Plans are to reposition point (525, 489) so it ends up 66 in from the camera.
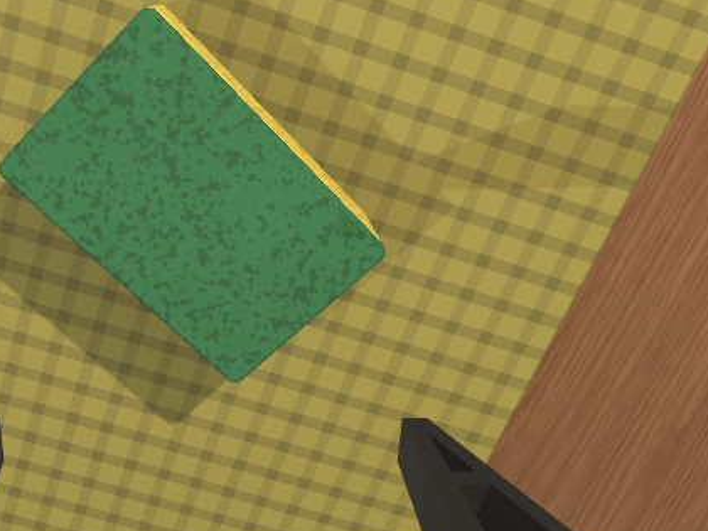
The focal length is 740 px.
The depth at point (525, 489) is 55 in.
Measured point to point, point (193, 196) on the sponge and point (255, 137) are 1 in apart.
